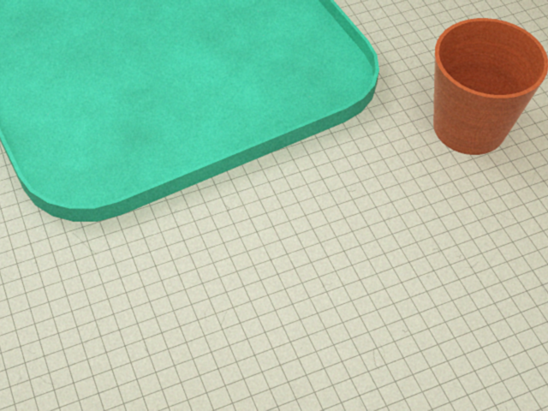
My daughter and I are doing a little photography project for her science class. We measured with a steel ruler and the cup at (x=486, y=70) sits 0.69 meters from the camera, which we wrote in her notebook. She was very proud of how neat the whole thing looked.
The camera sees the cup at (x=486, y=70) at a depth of 0.69 meters.
